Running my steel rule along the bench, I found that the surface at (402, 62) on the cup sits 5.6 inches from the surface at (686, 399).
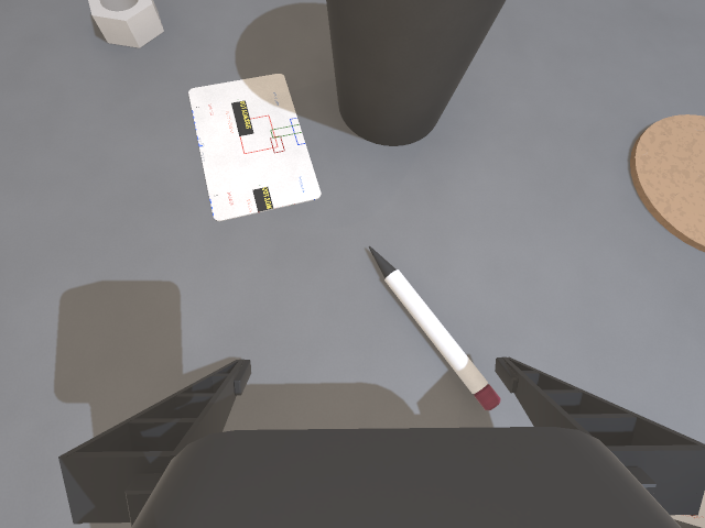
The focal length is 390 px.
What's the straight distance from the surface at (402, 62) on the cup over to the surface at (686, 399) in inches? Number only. 5.6
